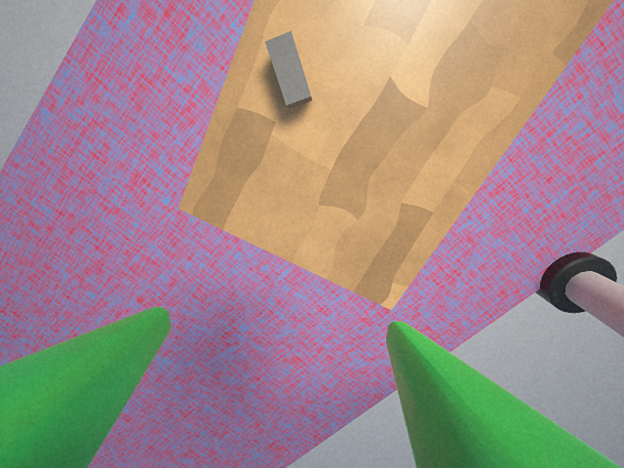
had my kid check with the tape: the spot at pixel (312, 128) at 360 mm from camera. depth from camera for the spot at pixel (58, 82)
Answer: 352 mm.
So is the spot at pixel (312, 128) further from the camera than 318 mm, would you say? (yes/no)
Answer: yes
